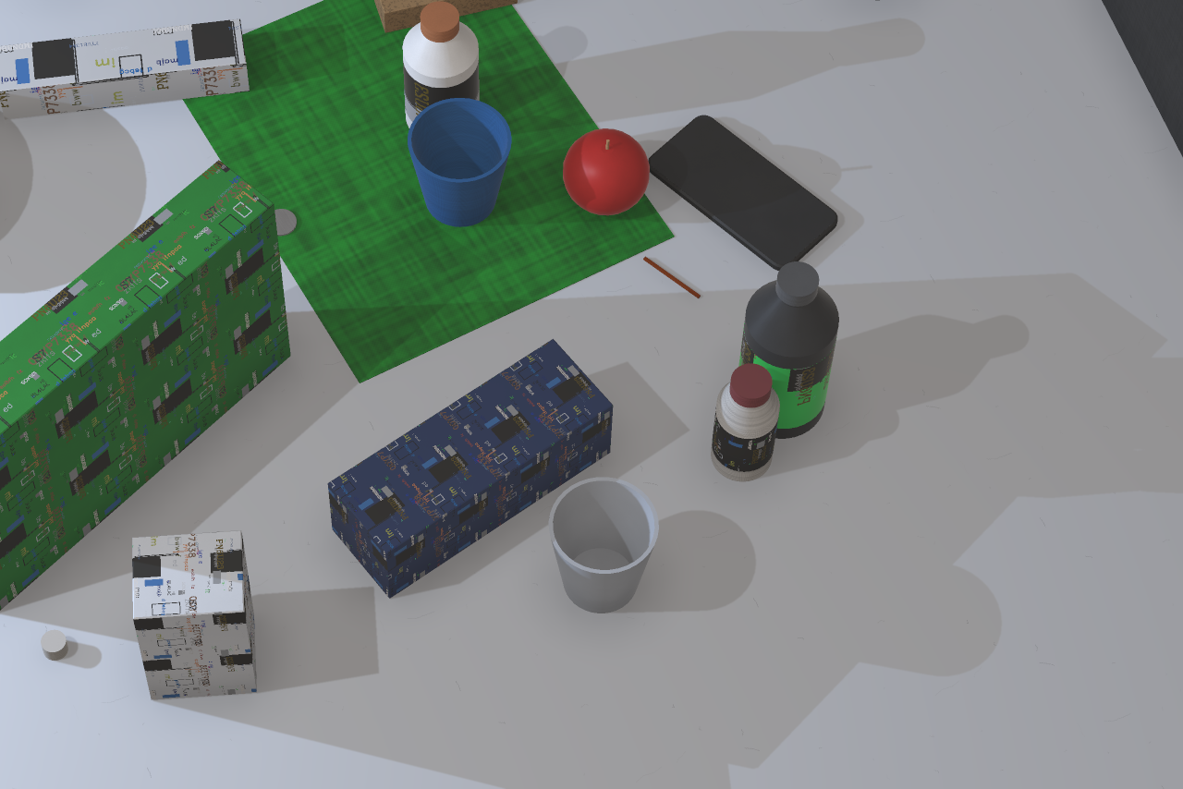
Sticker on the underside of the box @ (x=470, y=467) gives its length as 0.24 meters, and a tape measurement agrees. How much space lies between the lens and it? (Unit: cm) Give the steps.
Actual size = 24.0 cm (as stated)
Opposite edges: (348, 547), (594, 384)
Apparent size = sqrt((594 - 348)^2 + (547 - 384)^2) = 295 px
Focal length ≈ 3060 px
Depth = focal length * actual size / apparent size = 3060 * 24.0 / 295 = 248.9 cm
